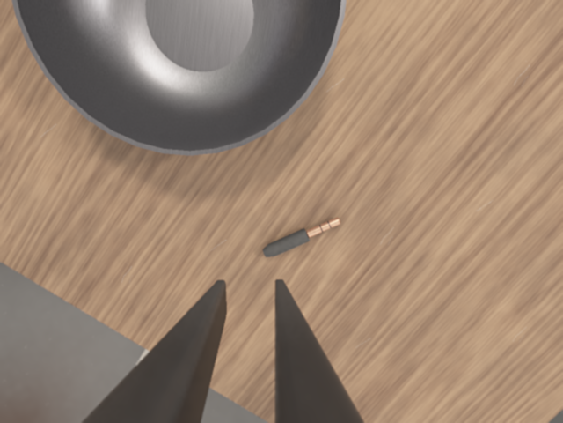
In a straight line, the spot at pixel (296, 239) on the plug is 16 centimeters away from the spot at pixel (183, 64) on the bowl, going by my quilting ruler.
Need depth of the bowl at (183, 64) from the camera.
The bowl at (183, 64) sits 26.4 centimeters from the camera.
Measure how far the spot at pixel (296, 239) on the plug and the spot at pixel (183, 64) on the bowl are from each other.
The spot at pixel (296, 239) on the plug and the spot at pixel (183, 64) on the bowl are 16 centimeters apart.
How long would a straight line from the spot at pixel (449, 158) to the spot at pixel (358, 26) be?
As the crow flies, the spot at pixel (449, 158) to the spot at pixel (358, 26) is 12.6 centimeters.
